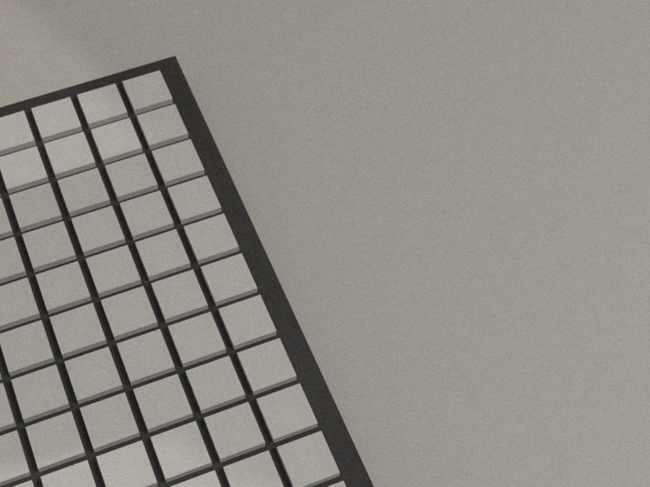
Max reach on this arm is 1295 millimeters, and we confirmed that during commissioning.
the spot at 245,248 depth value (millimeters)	444
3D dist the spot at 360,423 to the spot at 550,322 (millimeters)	83
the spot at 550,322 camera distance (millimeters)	446
